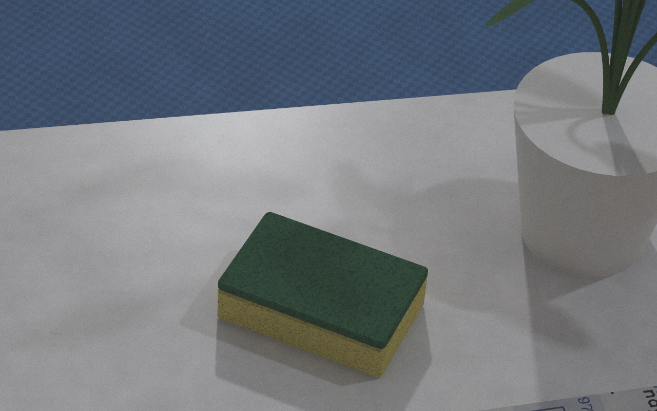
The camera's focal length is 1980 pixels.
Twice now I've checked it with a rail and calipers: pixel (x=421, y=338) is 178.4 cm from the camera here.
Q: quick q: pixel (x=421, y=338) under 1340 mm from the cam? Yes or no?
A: No
